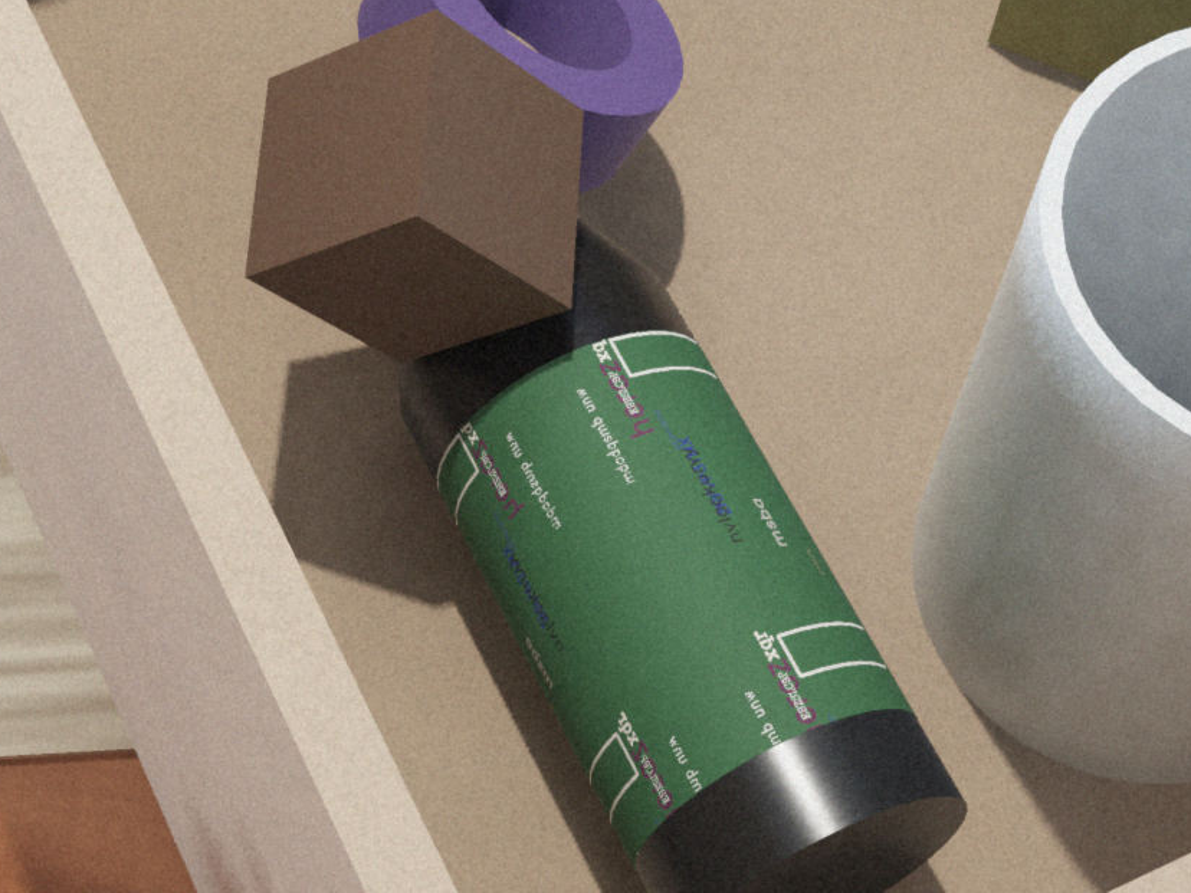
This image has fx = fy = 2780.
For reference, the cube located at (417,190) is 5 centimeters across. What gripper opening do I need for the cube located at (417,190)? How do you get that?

Real size ~ 5.0 cm (your figure)
There's nothing to calculate: the width is 5.0 cm.
